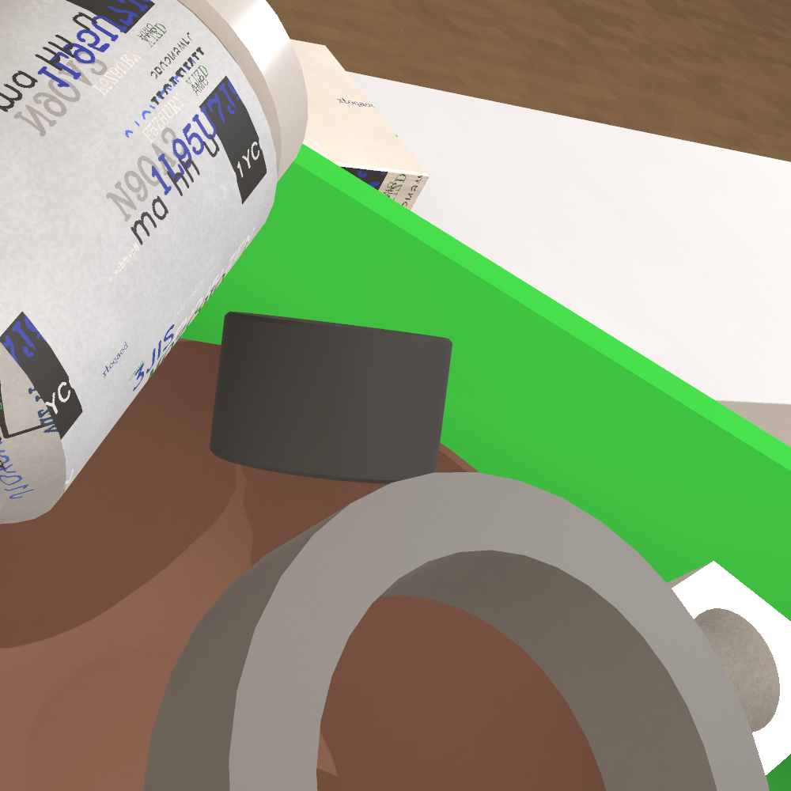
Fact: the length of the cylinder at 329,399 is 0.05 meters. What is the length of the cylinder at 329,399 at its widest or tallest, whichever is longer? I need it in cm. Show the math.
Physical size: about 5.0 cm (your figure)
There's nothing to calculate: the length is 5.0 cm.
